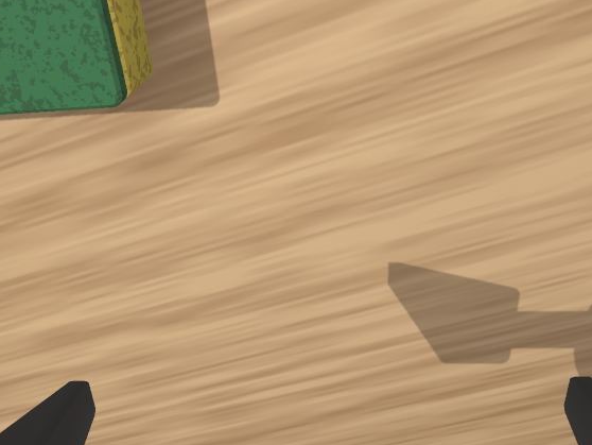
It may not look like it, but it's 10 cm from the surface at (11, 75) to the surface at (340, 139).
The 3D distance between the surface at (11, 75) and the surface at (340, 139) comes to 10 cm.
